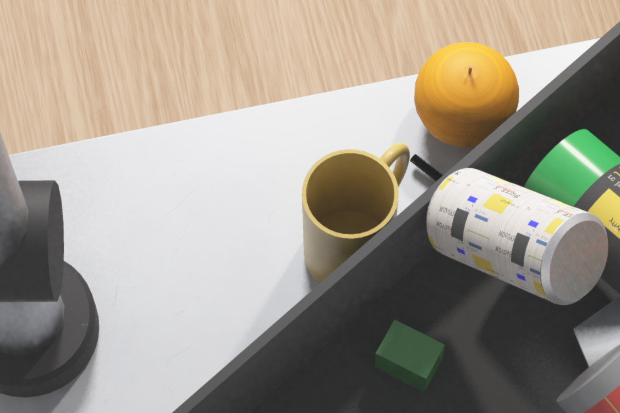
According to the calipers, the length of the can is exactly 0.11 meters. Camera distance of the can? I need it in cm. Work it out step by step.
Real span: about 11.0 cm (from the question)
Opposite edges: (429, 203), (603, 270)
Span in pixels = sqrt((603 - 429)^2 + (270 - 203)^2) = 186 px
Focal length: about 1940 px
Depth = focal length * real span / span in pixels = 1940 * 11.0 / 186 = 114.7 cm
